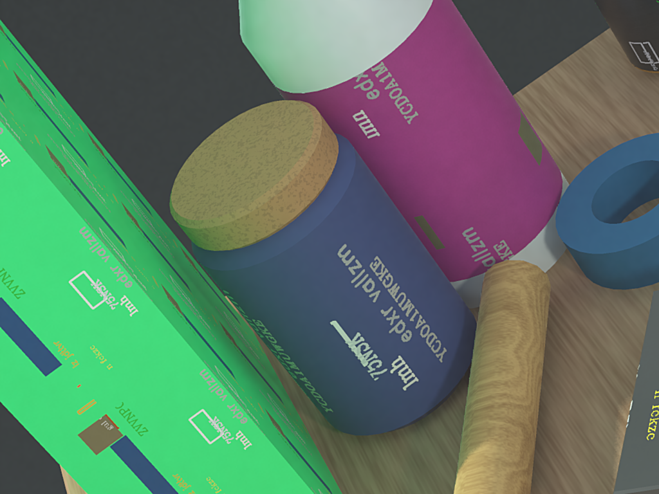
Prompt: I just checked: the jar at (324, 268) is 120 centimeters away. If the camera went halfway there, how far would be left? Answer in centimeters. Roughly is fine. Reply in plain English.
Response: It works out to 60 centimeters.

